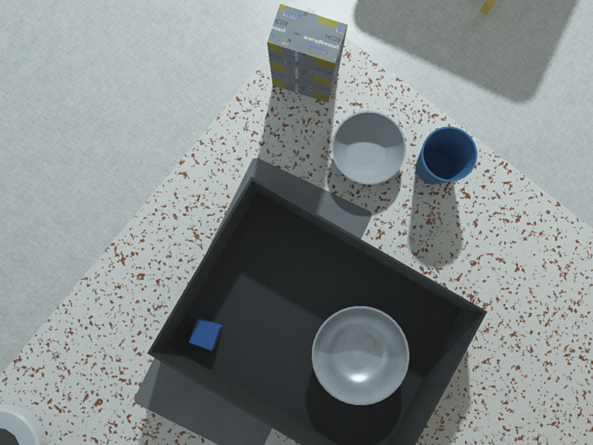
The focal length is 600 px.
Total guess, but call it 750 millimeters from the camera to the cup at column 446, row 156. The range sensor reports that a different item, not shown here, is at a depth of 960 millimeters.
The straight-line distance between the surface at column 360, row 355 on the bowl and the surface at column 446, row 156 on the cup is 362 millimeters.
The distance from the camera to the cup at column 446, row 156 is 1014 millimeters.
